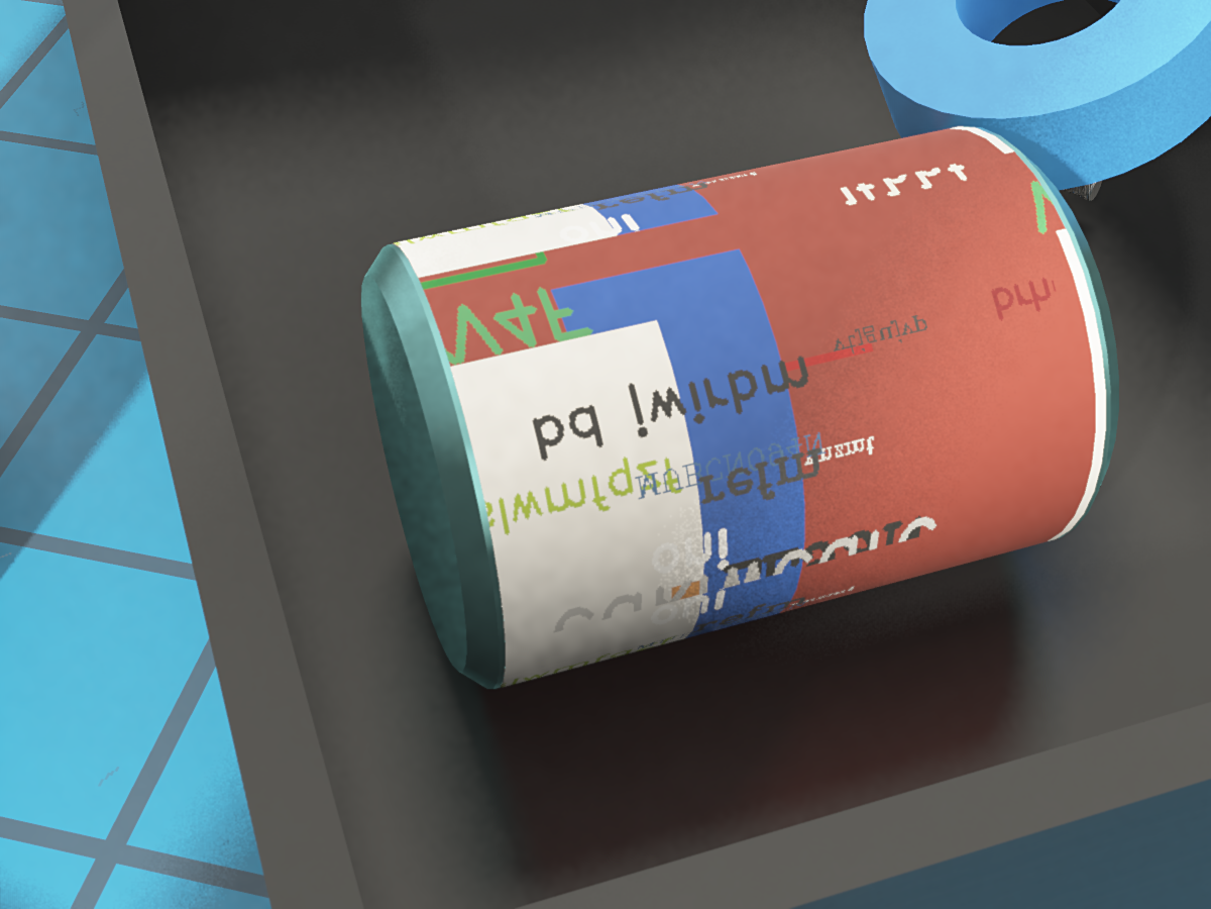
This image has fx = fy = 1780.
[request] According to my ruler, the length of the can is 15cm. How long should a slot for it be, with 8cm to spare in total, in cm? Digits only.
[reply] 23
